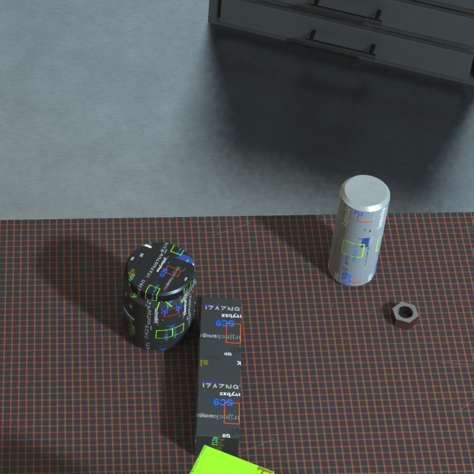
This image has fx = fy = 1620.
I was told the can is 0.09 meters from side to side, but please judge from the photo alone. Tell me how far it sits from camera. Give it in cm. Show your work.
Real span ≈ 5.2 cm
Edge pixels: (334, 225), (382, 235)
Apparent span = sqrt((382 - 334)^2 + (235 - 225)^2) = 49 px
Distance from the camera = focal length * real span / apparent span = 1620 * 5.2 / 49 = 171.9 cm
